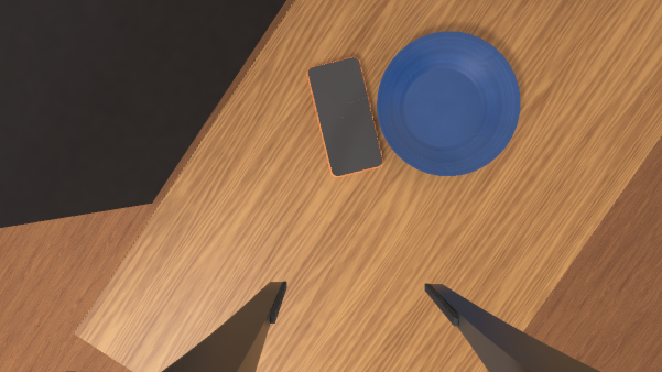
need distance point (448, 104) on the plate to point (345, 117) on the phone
Somewhere around 14.6 centimeters.
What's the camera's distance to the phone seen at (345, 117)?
42.1 centimeters, roughly.
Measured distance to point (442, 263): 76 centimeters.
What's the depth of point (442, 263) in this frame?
Depth: 76 centimeters.
